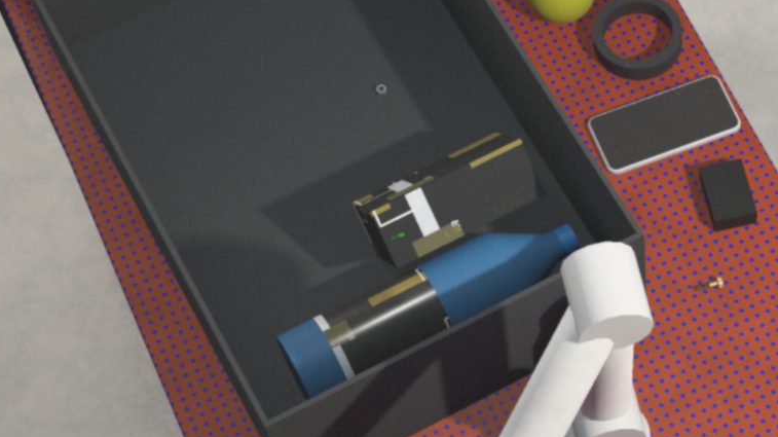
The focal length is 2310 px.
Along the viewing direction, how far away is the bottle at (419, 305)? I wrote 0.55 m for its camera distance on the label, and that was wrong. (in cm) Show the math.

Actual size ≈ 7.0 cm
Edges: (415, 267), (445, 329)
Size in pixels = √((445 - 415)² + (329 - 267)²) = 69 px
Distance = focal length · actual size / size in pixels = 2310 · 7.0 / 69 = 234.3 cm
